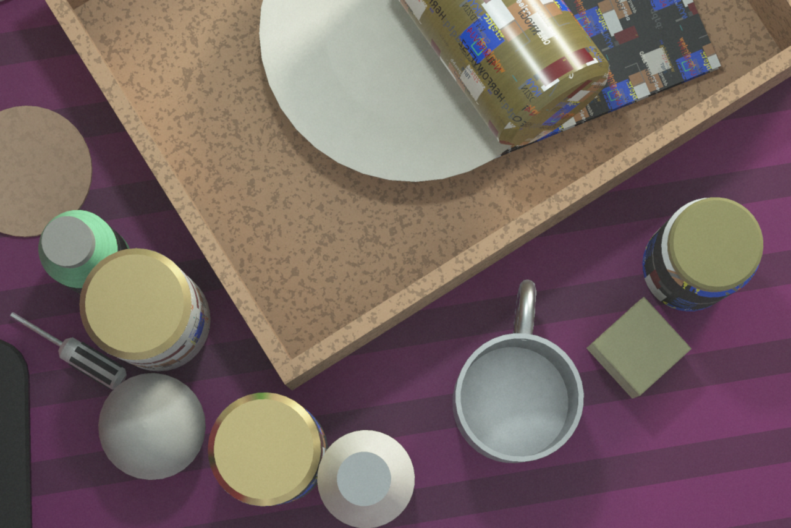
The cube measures 5 cm across.
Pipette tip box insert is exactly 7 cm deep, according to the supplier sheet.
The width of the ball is 7 cm.
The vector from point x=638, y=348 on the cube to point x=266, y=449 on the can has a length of 25 cm.
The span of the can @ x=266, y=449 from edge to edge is 7 cm.
